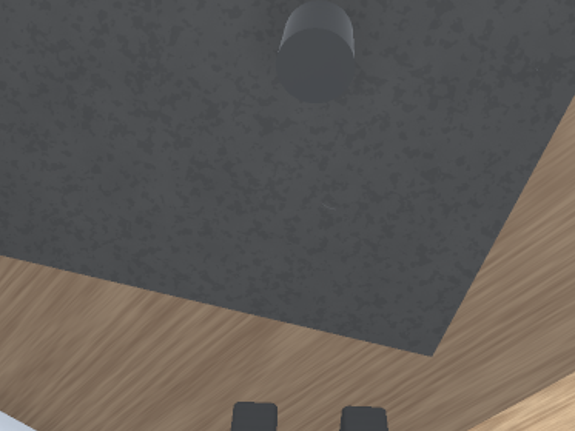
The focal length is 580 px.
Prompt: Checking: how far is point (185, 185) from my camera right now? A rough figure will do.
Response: roughly 48 centimeters

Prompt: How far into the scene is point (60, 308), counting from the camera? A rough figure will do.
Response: roughly 58 centimeters

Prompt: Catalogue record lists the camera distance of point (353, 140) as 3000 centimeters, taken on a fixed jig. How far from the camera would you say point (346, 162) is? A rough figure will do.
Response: roughly 46 centimeters

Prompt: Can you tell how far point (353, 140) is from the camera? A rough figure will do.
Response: 3000 centimeters can't be right. It looks like about 45 centimeters.

